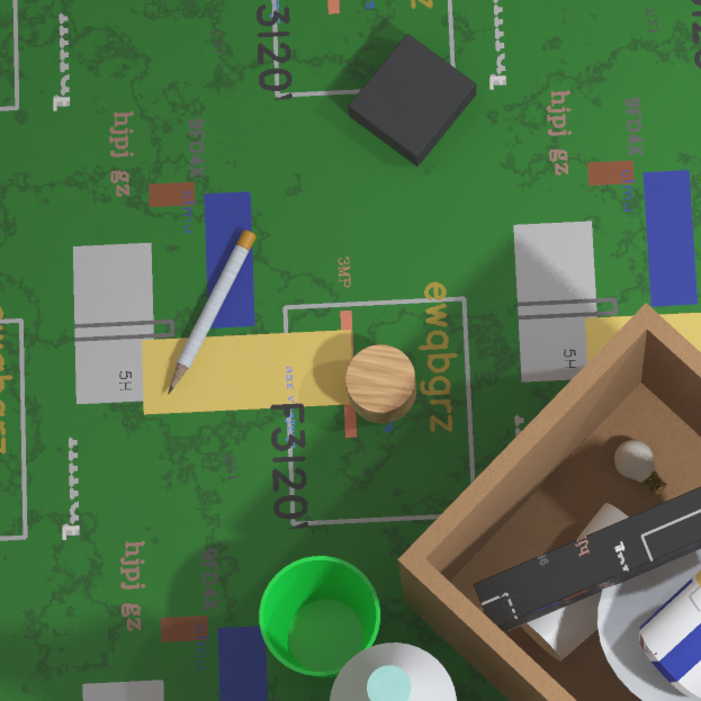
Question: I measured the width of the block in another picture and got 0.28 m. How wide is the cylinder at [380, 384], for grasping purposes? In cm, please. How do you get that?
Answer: Distance from the camera ~ 308.1 cm
Opposite edges: (345, 383), (415, 383)
Apparent size = 415 - 345 = 70 px
Focal length ~ 4090 px
Physical size = distance from the camera * apparent size / focal length = 308.1 * 70 / 4090 = 5.3 cm
